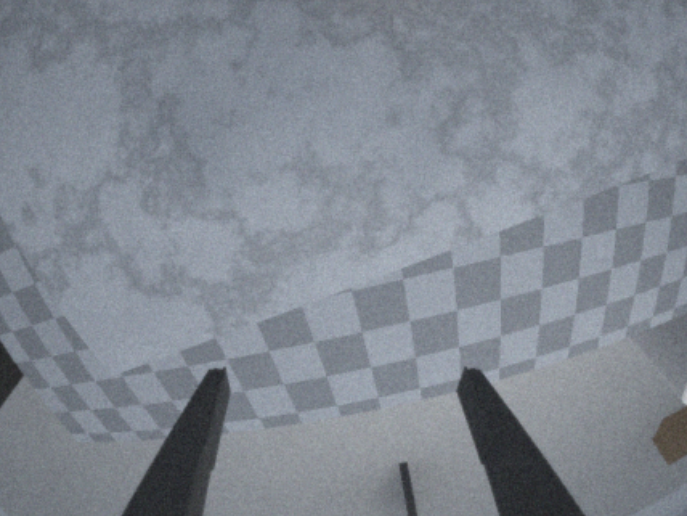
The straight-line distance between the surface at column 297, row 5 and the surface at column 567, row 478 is 2910 mm.
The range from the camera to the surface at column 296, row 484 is 1756 mm.
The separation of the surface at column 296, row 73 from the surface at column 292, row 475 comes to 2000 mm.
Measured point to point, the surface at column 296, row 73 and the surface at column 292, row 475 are 2000 mm apart.
